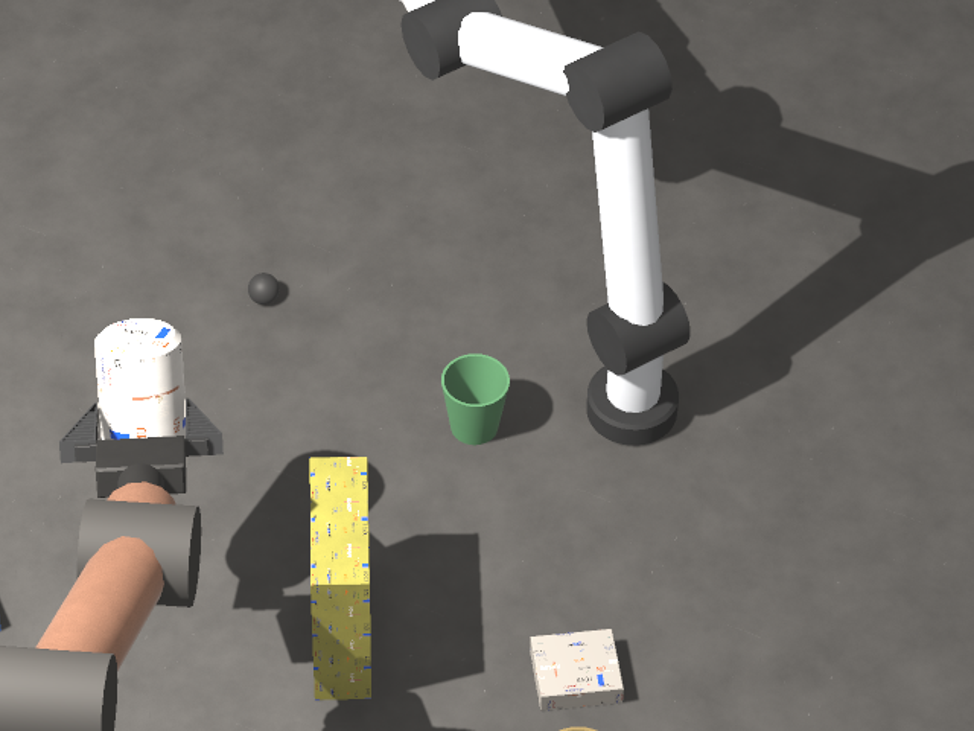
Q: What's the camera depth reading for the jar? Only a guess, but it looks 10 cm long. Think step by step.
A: Real size ≈ 11.7 cm
Endpoints: (136, 318), (144, 435)
Apparent size = √((144 - 136)² + (435 - 318)²) = 117 px
Focal length ≈ 3470 px
Distance from the camera = focal length × real size / apparent size = 3470 × 11.7 / 117 = 347.0 cm
